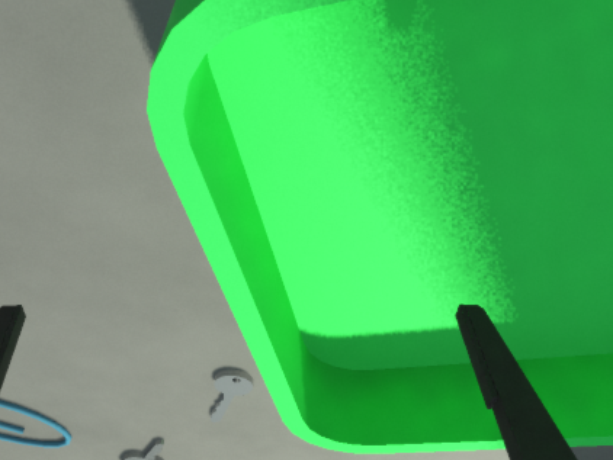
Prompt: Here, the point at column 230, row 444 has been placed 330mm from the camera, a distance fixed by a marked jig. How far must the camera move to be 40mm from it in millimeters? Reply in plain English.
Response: That would be 290mm.

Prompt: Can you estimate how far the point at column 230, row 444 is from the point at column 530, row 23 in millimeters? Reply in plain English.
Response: Going straight from the point at column 530, row 23 to the point at column 230, row 444 covers 268mm.

